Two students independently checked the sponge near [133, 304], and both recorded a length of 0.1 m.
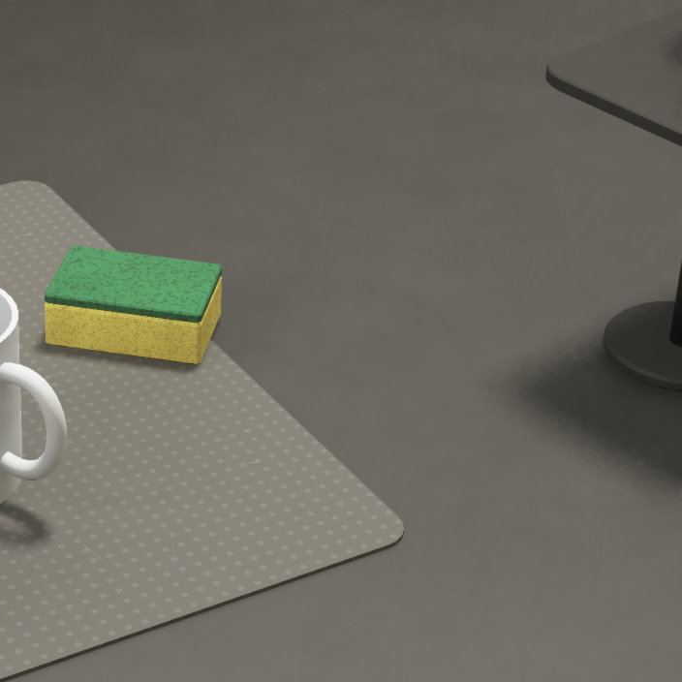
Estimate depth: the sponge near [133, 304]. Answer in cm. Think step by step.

Physical span = 10.0 cm, as given
Edges: (45, 293), (219, 316)
Span in the image = sqrt((219 - 45)^2 + (316 - 293)^2) = 176 px
Focal length ≈ 2180 px
Depth = focal length * physical span / span in the image = 2180 * 10.0 / 176 = 123.9 cm
